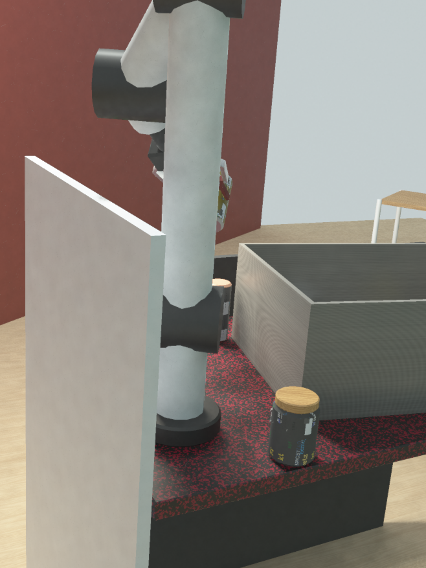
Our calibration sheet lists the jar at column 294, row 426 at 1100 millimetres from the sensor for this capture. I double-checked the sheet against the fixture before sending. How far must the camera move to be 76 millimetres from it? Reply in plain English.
It works out to 1024 millimetres.
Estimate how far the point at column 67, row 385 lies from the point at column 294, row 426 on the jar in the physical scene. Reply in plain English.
418 millimetres
